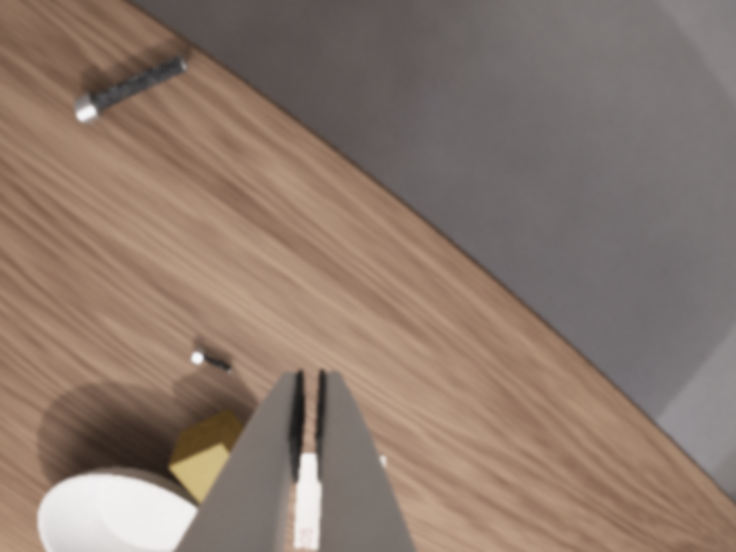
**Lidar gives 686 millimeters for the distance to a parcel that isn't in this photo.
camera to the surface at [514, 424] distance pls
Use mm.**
324 millimeters

